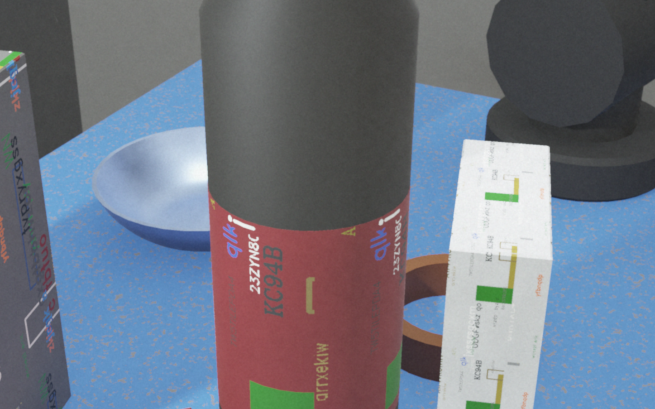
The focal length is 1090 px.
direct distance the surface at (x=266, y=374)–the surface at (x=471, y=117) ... 47.6 centimetres.
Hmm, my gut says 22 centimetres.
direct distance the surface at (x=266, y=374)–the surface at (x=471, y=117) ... 47.6 centimetres.
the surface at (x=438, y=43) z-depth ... 348.2 centimetres.
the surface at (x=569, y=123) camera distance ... 75.7 centimetres.
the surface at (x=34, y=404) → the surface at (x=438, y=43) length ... 304.7 centimetres.
